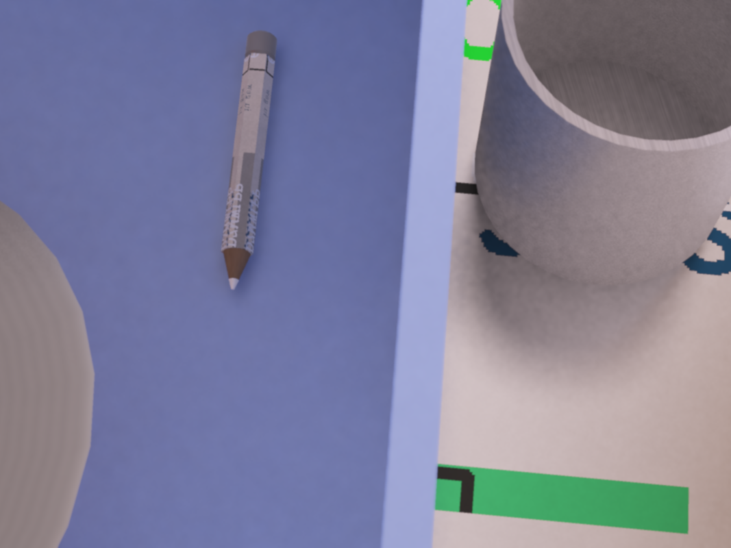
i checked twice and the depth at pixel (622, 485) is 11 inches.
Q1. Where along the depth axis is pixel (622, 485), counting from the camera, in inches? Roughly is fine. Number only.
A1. 11

